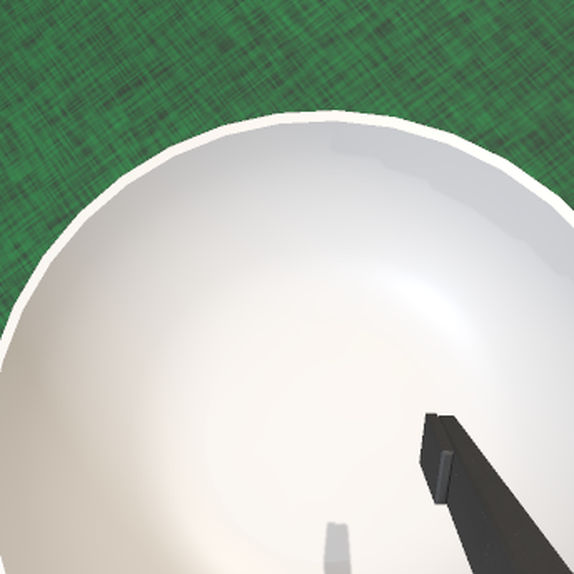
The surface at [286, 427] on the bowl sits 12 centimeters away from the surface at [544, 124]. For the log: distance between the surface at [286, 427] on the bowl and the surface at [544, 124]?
12 centimeters
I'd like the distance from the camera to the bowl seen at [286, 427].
22.9 centimeters
